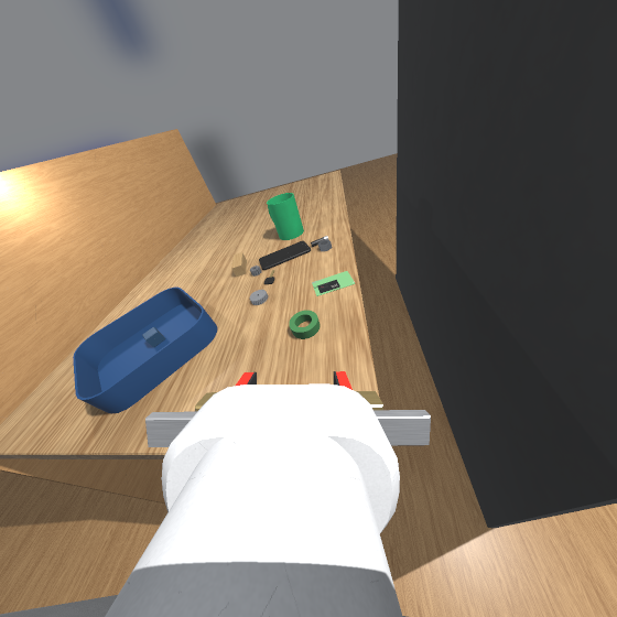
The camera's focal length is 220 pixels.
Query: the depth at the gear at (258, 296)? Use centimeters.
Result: approximately 50.8 cm
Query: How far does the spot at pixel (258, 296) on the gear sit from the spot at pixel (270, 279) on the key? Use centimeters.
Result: approximately 7.8 cm
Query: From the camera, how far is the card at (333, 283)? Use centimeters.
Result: approximately 49.4 cm
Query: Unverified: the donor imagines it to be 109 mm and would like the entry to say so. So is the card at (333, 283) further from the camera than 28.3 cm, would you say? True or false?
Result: true
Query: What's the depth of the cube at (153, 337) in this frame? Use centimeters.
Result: approximately 47.9 cm
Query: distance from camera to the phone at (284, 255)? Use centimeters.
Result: approximately 63 cm
